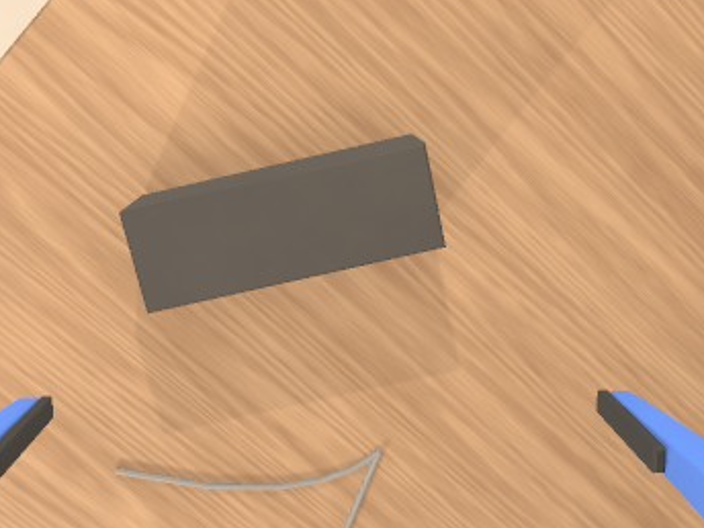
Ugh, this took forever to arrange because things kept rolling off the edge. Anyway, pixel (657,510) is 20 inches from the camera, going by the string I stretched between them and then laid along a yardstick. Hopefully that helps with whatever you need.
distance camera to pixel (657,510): 20 inches
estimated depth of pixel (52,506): 19.3 inches
